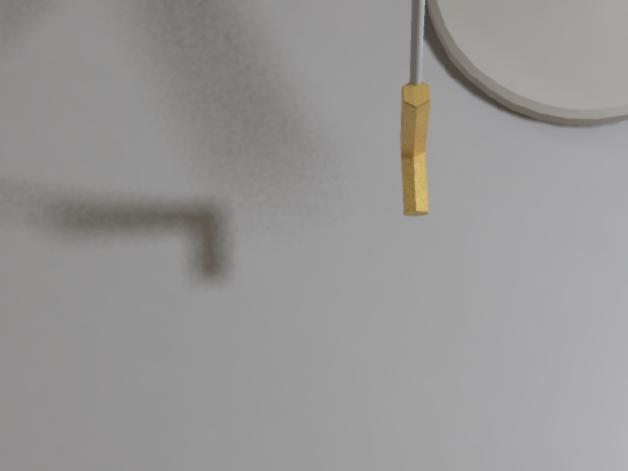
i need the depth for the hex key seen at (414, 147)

Approx. 47 cm

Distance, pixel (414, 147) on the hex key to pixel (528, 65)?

Approx. 15 cm

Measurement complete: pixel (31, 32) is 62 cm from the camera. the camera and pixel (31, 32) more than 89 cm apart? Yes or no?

No

